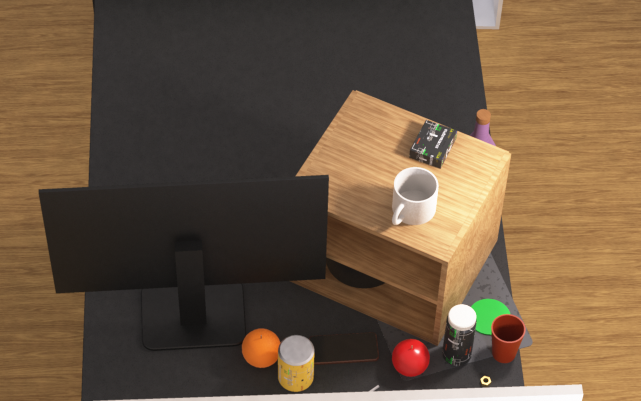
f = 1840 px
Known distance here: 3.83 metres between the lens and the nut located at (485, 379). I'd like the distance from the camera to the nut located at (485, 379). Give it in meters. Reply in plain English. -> It's 3.83 metres, as stated.
